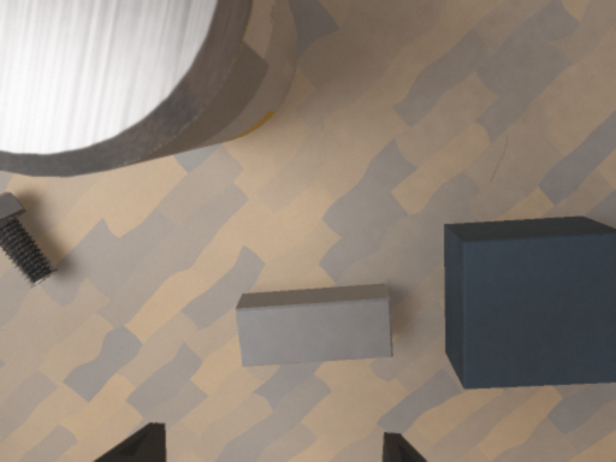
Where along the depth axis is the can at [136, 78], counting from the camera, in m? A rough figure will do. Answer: 0.07
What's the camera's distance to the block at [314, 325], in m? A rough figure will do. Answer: 0.19
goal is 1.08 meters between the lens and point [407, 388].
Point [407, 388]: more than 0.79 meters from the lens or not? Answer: nope
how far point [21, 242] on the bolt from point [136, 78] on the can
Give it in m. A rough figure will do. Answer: 0.15
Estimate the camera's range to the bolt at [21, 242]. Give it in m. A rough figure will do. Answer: 0.19
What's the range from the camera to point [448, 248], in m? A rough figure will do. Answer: 0.19
